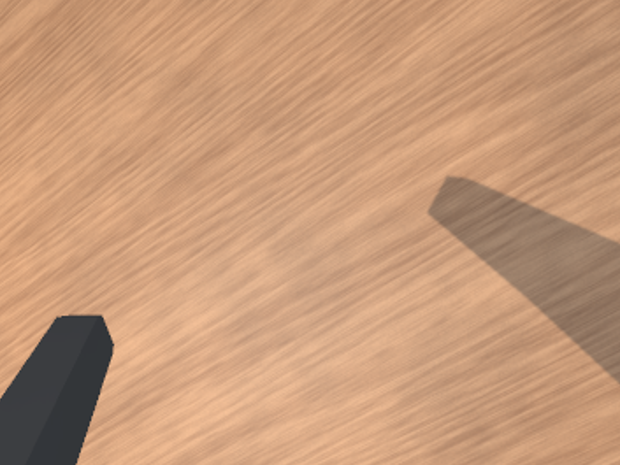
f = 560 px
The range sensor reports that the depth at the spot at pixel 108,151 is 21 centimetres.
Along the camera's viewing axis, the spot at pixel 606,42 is 14 centimetres out.
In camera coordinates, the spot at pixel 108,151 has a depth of 21 centimetres.
